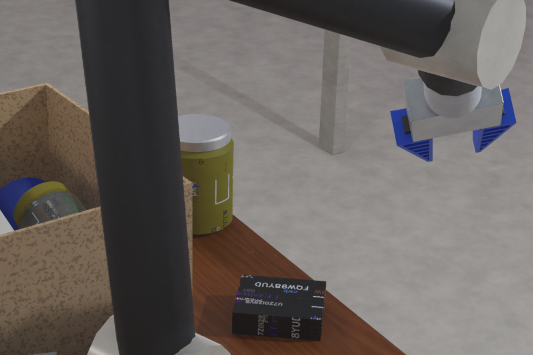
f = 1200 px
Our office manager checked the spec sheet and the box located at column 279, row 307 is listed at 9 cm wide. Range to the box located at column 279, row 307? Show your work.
Actual span = 9.0 cm (your figure)
Edge pixels: (234, 303), (323, 311)
Apparent span = sqrt((323 - 234)^2 + (311 - 303)^2) = 89 px
Depth = focal length * actual span / apparent span = 1200 * 9.0 / 89 = 121.3 cm
